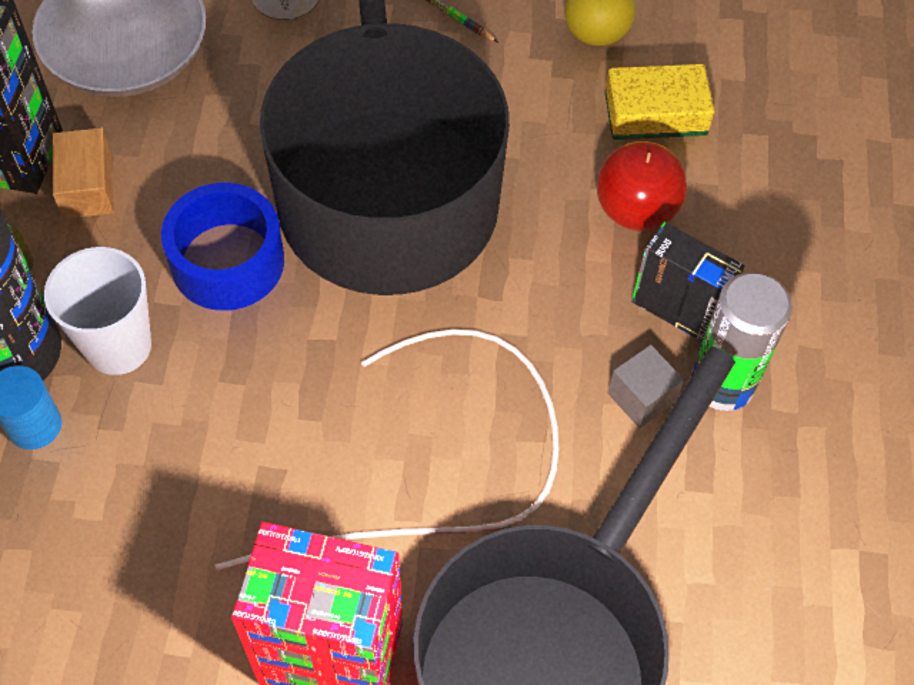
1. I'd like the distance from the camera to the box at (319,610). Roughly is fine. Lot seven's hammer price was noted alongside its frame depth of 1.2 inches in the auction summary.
33 inches
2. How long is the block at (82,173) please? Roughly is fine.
3 inches
